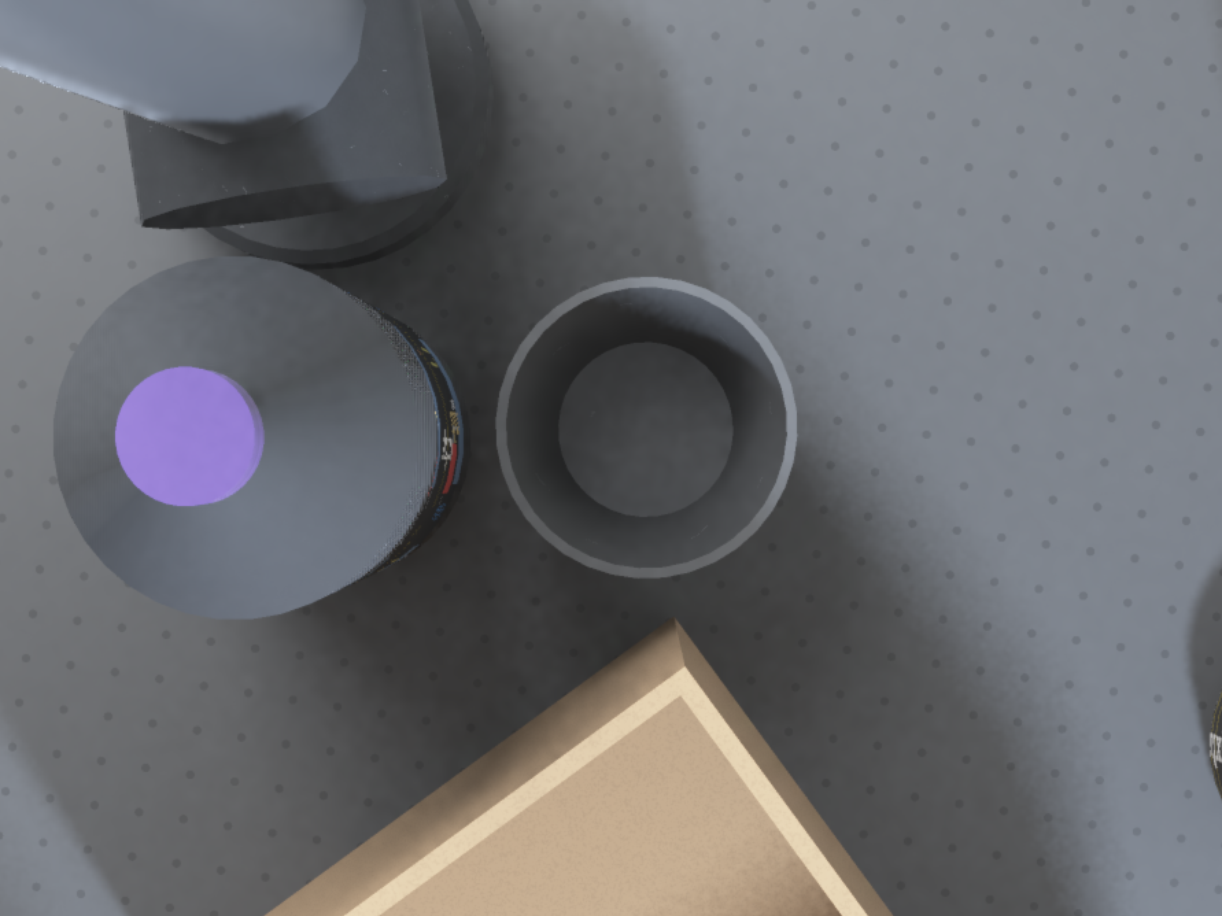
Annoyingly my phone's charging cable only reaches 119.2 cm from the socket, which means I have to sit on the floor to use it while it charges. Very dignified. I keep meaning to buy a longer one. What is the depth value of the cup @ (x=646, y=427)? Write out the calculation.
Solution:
True span ≈ 8.8 cm
Edges: (497, 427), (796, 427)
Span in the image = 796 − 497 = 299 px
Focal length ≈ 2950 px
Depth = focal length × true span / span in the image = 2950 × 8.8 / 299 = 86.8 cm
